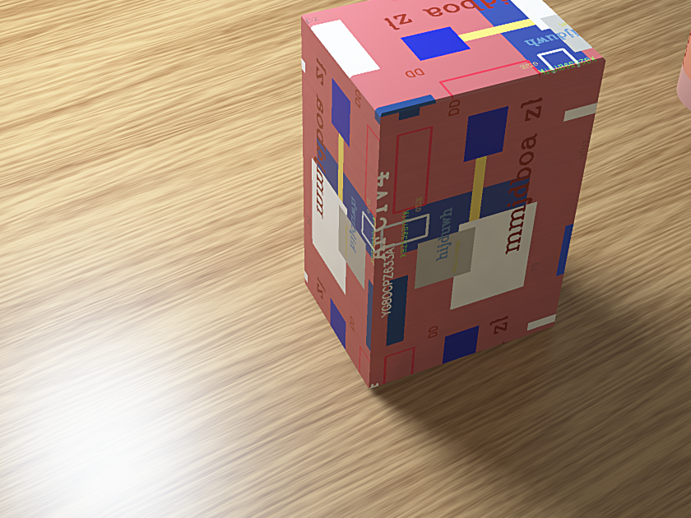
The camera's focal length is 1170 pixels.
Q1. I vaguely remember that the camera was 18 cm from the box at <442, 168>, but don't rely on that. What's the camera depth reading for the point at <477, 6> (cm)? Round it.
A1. Approx. 39 cm

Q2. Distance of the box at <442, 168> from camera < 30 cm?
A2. No

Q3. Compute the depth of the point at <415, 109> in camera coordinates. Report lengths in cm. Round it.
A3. Approx. 35 cm

